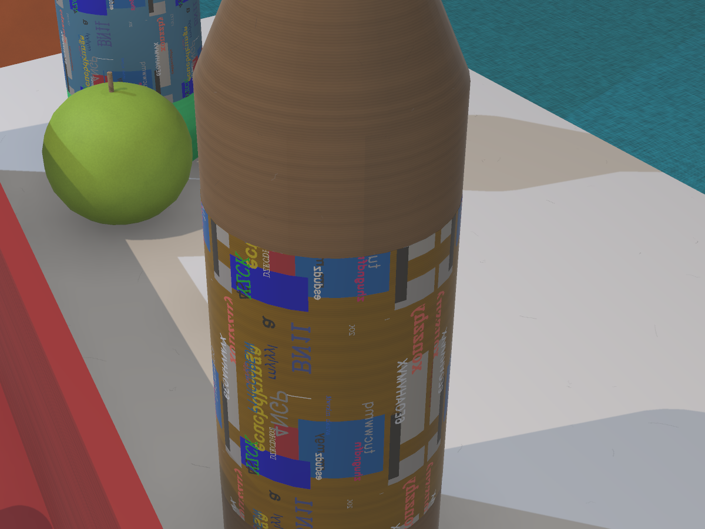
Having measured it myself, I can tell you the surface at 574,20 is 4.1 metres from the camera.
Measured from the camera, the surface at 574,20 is 4.1 metres away.
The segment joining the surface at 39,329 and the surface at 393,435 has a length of 0.138 metres.
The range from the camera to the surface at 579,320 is 0.7 metres.
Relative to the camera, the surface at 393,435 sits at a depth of 0.456 metres.
